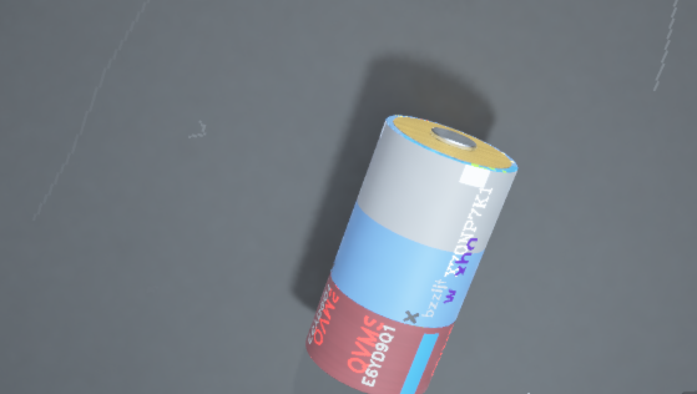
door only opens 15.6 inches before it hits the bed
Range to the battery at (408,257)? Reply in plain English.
Close to 9 inches.
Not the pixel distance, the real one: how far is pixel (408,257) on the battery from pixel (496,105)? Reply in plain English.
It's about 1.9 inches.
